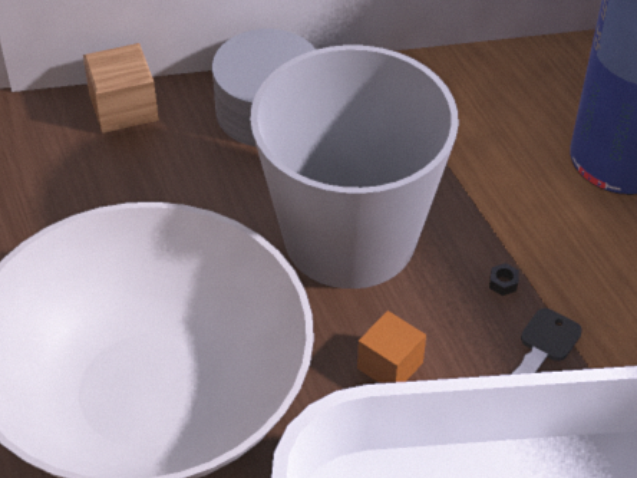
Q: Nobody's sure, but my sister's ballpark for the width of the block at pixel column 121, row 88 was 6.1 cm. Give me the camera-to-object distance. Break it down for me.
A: True size ≈ 3.2 cm
Endpoints: (89, 94), (152, 80)
Size in the image = √((152 − 89)² + (94 − 80)²) = 65 px
Focal length ≈ 1380 px
Depth = focal length × true size / size in the image = 1380 × 3.2 / 65 = 67.9 cm
